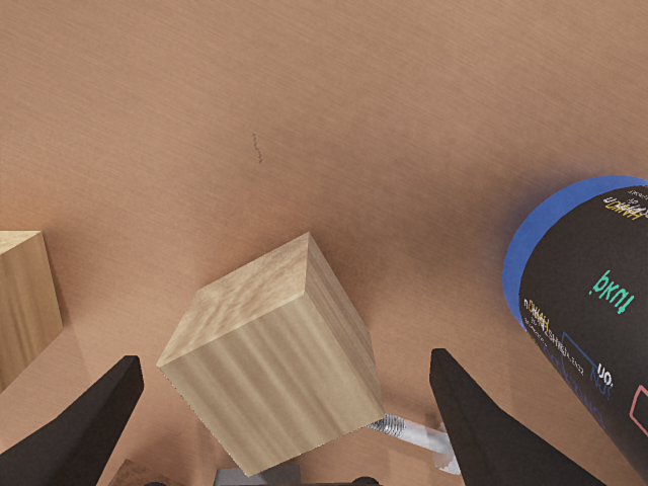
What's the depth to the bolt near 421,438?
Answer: Looks like 17.6 cm.
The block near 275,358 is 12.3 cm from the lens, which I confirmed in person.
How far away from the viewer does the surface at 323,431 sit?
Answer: That's 13.2 cm.
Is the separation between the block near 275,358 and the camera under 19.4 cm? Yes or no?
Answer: Yes.
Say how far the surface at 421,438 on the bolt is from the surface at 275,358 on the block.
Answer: I get 8.6 cm.
